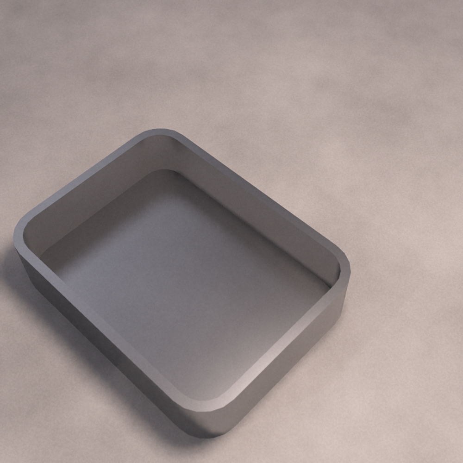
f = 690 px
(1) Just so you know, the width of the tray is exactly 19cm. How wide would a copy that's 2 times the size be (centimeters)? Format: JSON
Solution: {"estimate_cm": 38}
